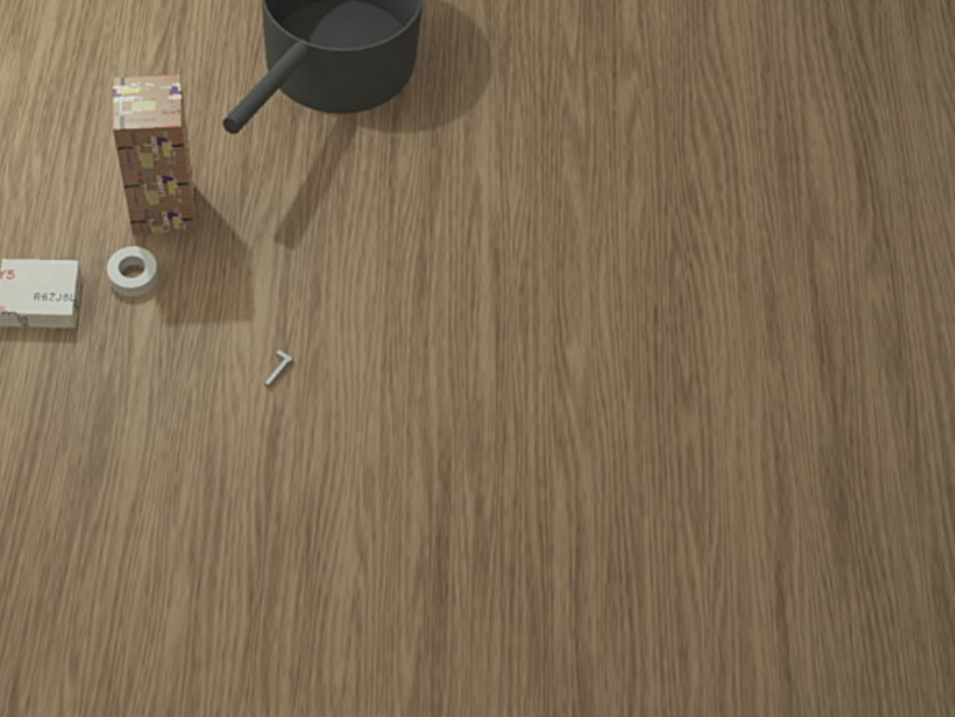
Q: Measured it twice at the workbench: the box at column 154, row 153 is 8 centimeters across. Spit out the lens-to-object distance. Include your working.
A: True size = 8.0 cm, as given
Edges: (119, 159), (188, 151)
Apparent size = sqrt((188 - 119)^2 + (159 - 151)^2) = 69 px
Focal length: about 1390 px
Depth = focal length * true size / apparent size = 1390 * 8.0 / 69 = 161.2 cm
